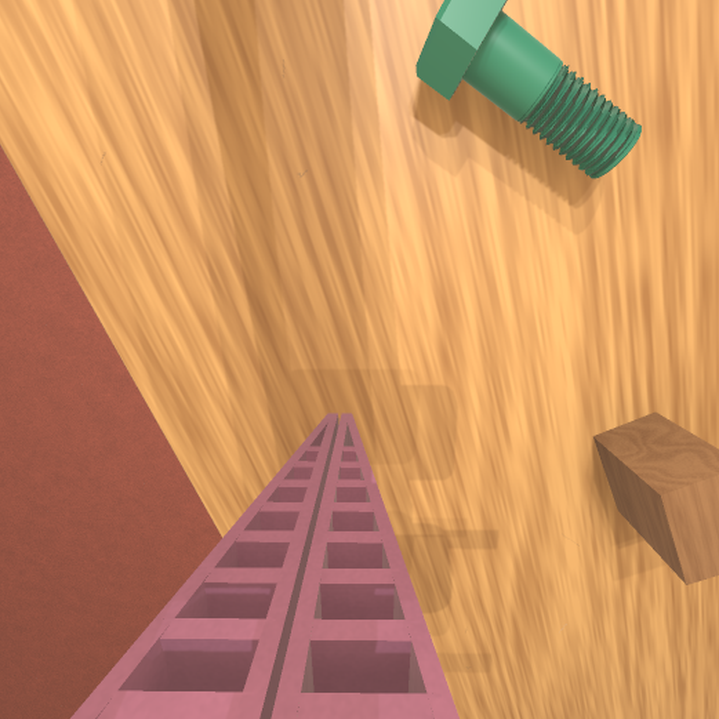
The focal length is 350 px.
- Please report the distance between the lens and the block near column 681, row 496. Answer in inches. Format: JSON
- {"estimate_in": 5.3}
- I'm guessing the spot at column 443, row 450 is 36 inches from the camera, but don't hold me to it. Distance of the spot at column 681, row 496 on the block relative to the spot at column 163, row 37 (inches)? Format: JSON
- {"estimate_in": 10.4}
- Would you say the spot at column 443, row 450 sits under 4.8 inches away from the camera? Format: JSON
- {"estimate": false}
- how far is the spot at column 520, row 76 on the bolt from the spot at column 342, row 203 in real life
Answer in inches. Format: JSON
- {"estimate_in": 2.9}
